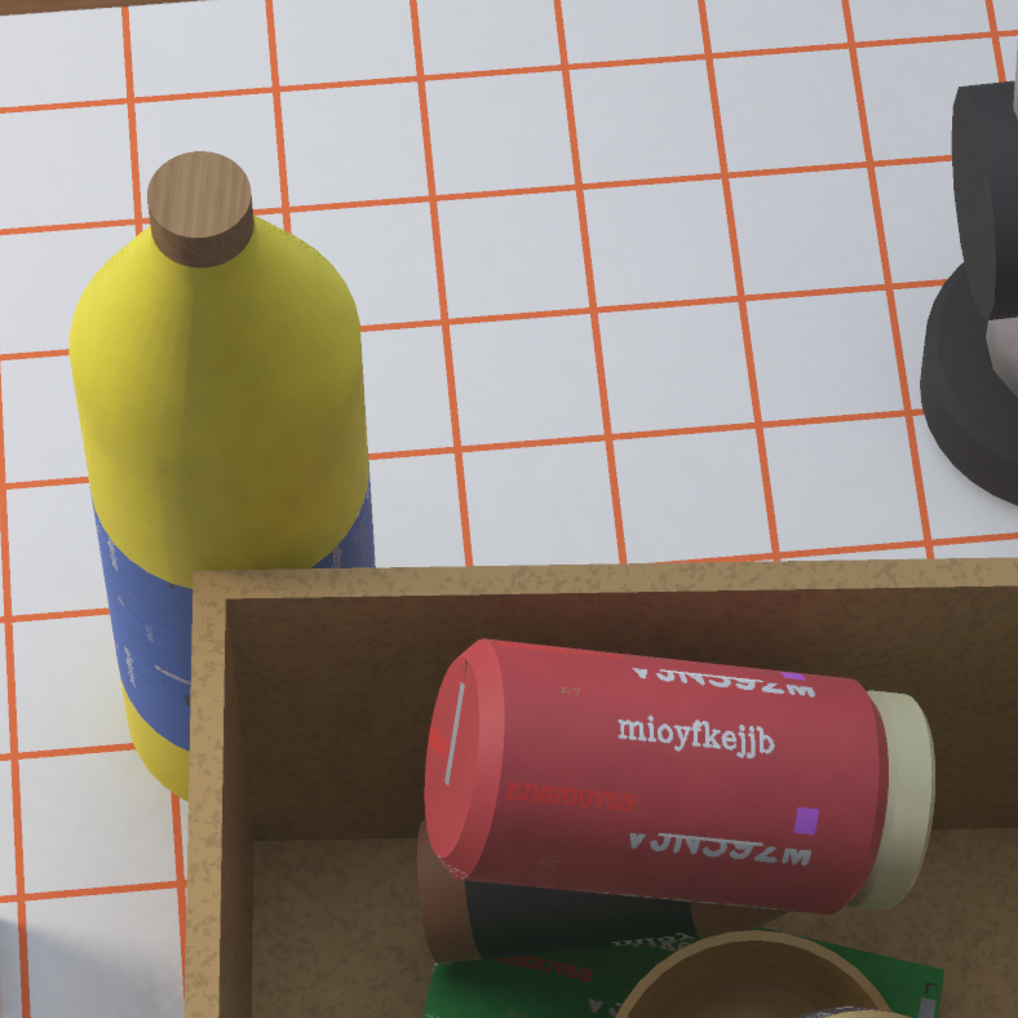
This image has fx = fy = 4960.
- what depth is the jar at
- 1.47 m
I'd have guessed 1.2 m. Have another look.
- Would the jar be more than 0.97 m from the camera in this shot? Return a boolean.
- true
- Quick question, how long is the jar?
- 0.15 m
